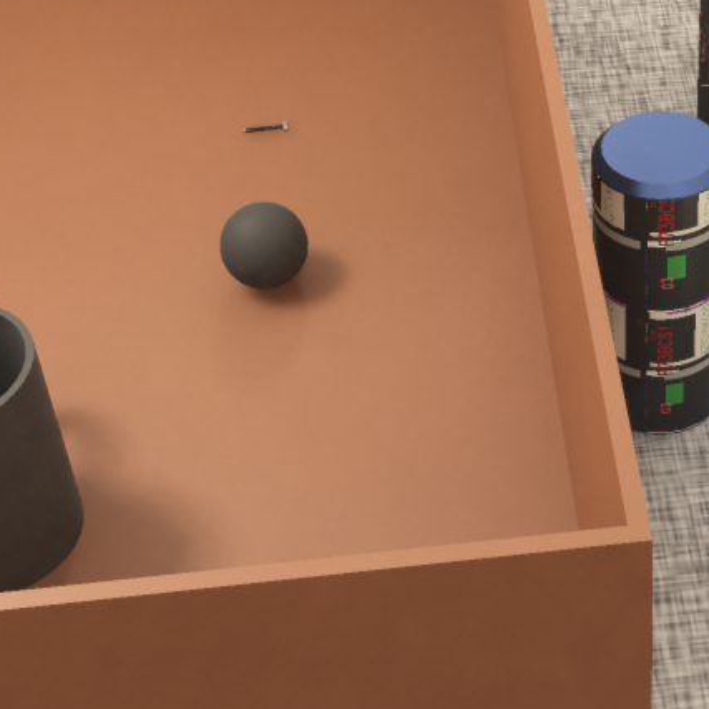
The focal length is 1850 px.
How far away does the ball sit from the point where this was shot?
81.7 cm.
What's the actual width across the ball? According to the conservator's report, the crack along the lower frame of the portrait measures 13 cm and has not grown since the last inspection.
3.9 cm.
